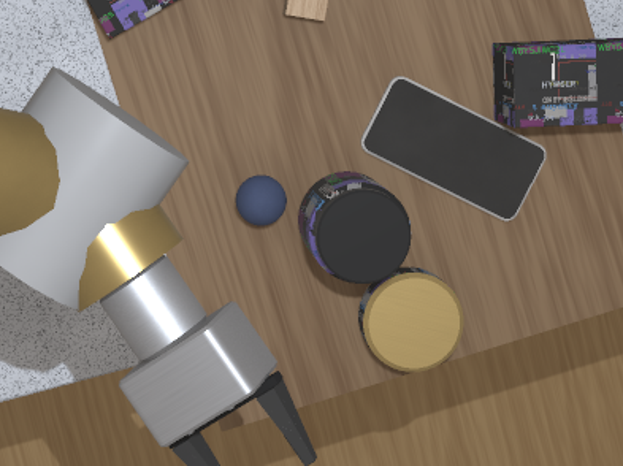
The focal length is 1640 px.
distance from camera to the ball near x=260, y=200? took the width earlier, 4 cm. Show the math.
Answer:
True size = 4.0 cm (from the question)
Edges: (236, 199), (286, 199)
Size in pixels = 286 - 236 = 50 px
Distance from the camera = focal length * true size / size in pixels = 1640 * 4.0 / 50 = 131.2 cm
